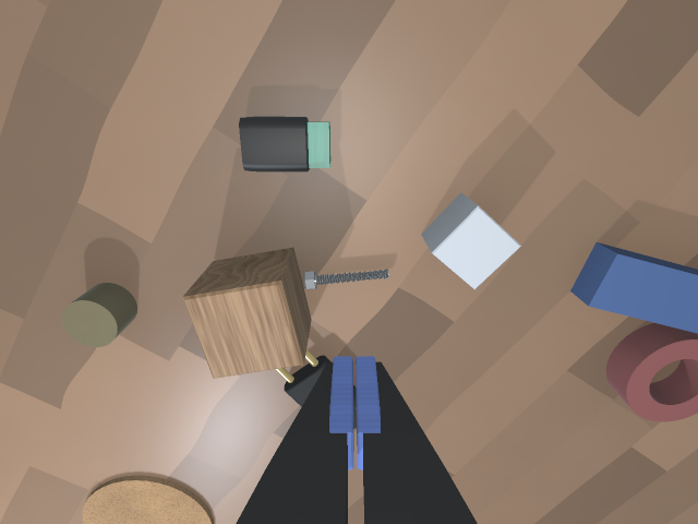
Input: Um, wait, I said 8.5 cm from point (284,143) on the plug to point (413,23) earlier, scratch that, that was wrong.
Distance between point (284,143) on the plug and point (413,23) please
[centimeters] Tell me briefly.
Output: Somewhere around 7.7 cm.
